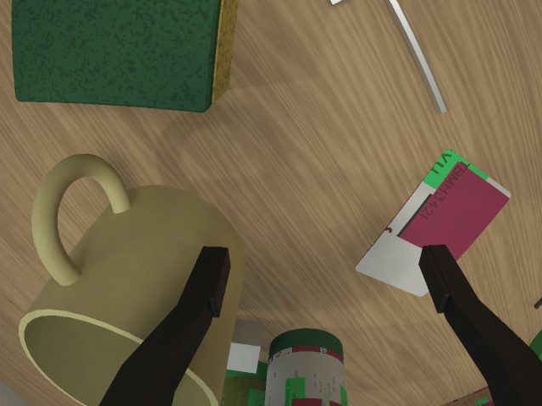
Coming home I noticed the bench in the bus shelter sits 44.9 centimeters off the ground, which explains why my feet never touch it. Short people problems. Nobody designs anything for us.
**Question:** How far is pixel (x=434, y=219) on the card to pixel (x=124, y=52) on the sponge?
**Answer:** 16.5 centimeters

